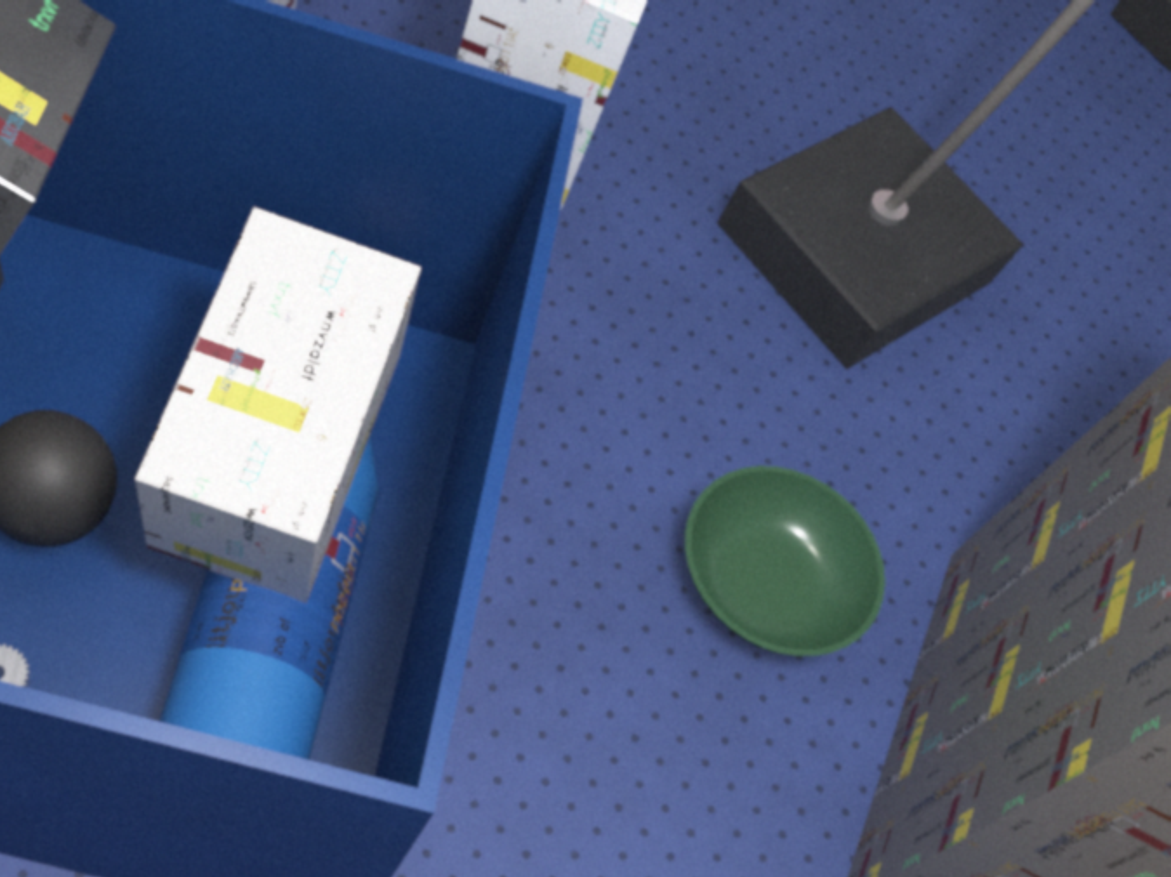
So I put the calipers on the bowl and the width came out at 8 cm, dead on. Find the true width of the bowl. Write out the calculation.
Physical span: about 8.0 cm, as given
There's nothing to calculate: the width is 8.0 cm.
